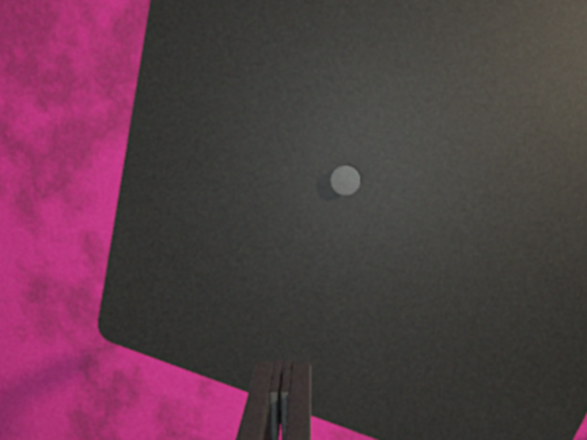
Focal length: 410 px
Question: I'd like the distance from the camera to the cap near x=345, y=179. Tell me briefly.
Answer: Roughly 31.3 centimetres from the viewpoint.

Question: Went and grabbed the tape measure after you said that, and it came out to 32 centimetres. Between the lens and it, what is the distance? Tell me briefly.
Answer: That's given as 32 centimetres.

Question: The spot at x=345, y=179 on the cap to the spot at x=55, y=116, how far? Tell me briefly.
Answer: It comes to 27.3 centimetres.

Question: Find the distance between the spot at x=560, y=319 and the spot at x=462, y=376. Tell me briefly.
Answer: 9.3 centimetres

